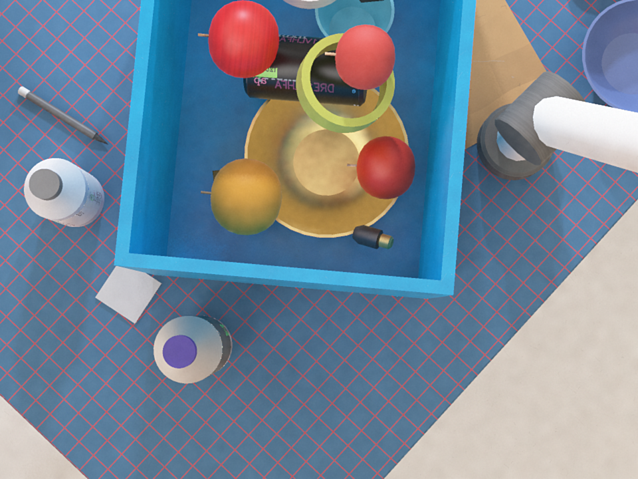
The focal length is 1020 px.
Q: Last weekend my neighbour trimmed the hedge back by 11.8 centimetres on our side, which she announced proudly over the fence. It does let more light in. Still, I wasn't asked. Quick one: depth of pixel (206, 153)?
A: Approx. 112.4 centimetres.
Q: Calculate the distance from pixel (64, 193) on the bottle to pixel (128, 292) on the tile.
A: Approx. 15.2 centimetres.
